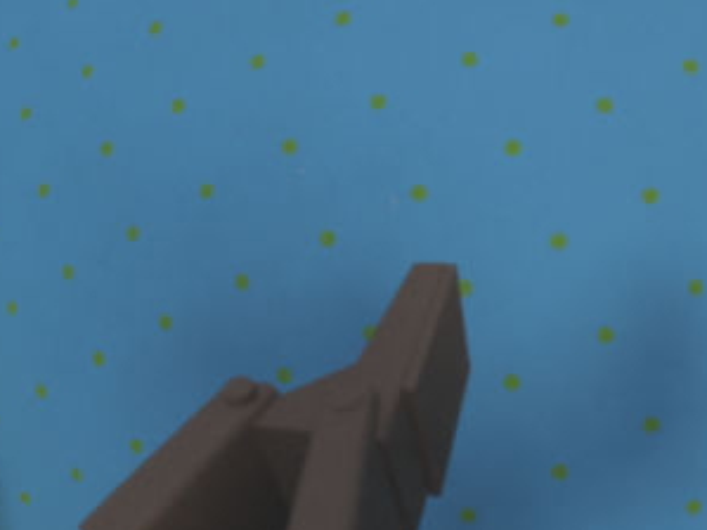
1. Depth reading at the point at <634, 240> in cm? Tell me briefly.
Looks like 15.4 centimetres.
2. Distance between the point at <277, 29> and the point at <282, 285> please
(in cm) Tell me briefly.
About 6.8 centimetres apart.
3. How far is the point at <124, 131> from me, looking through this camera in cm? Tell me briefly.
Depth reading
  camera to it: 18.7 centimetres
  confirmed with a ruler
That's 18.7 centimetres.
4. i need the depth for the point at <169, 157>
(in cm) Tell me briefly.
The camera is 18.3 centimetres from the point at <169, 157>.
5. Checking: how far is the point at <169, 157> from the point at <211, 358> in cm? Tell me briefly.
It comes to 5.5 centimetres.
